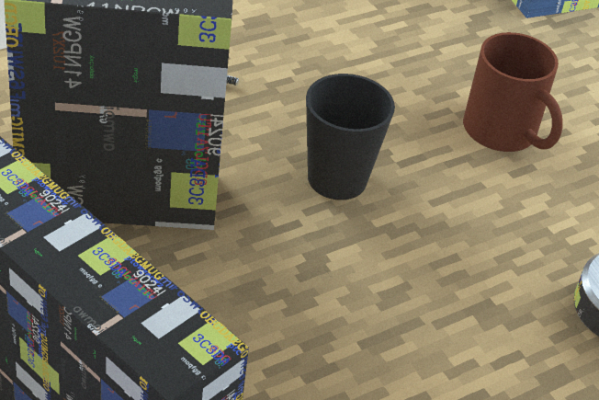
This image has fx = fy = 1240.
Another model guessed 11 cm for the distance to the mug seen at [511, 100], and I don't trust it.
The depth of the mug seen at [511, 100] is 111.2 cm.
